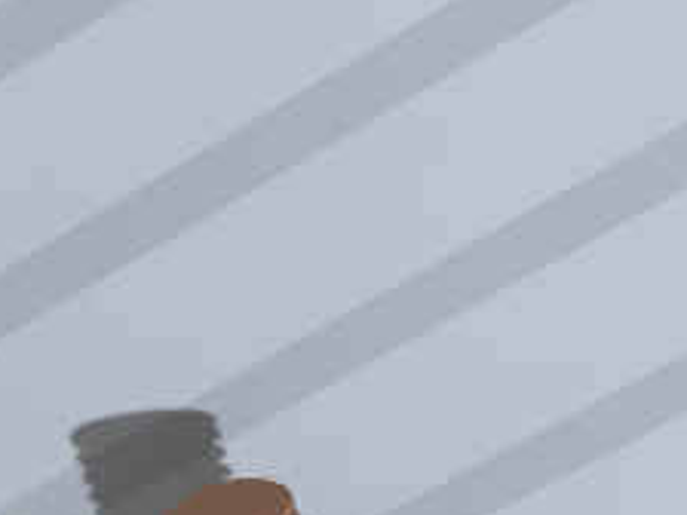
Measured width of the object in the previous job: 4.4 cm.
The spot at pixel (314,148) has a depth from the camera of 13.5 cm.
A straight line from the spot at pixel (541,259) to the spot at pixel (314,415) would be 2.8 cm long.
